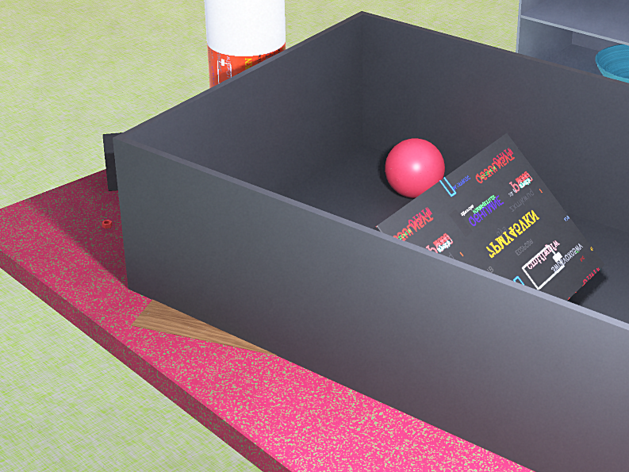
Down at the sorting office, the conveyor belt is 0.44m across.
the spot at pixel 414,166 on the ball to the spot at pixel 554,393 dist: 0.45m
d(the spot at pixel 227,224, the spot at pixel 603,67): 1.51m
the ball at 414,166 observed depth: 1.43m
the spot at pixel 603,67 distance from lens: 2.53m
